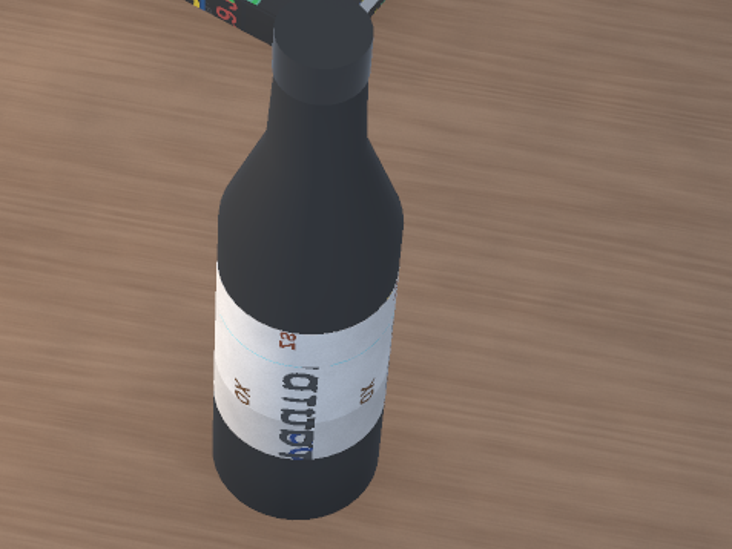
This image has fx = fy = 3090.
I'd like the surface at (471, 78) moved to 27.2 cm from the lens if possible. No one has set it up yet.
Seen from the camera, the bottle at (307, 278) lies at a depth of 97.6 cm.
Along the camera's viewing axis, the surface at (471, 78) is 121.4 cm out.
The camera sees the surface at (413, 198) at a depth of 117.8 cm.
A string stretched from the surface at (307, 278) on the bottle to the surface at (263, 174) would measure 3.7 cm.
